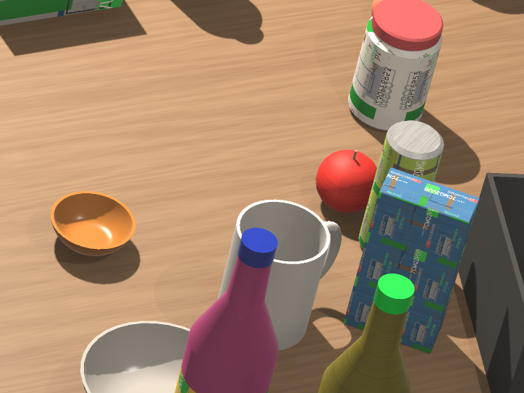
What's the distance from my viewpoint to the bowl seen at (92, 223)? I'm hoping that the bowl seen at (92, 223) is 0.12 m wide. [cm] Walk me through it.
Physical size ≈ 7.5 cm
Endpoints: (52, 223), (134, 223)
Size in pixels = 134 − 52 = 82 px
Focal length ≈ 4060 px
Distance from the camera = focal length × physical size ÷ size in pixels = 4060 × 7.5 ÷ 82 = 371.3 cm
